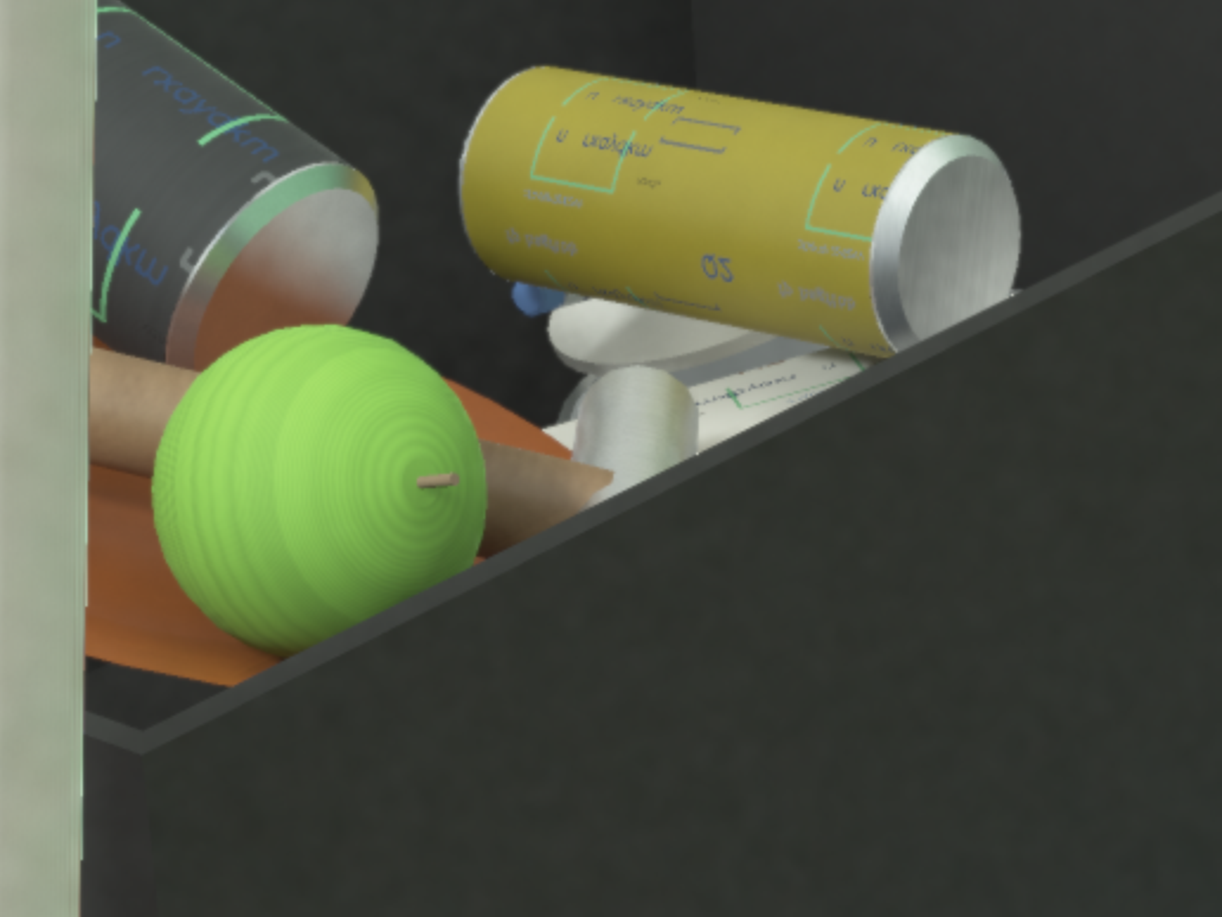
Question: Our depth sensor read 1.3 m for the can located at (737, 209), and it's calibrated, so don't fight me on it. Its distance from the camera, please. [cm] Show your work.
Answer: Depth = 130.0 cm (given)
There's nothing to calculate: the depth is 130.0 cm.
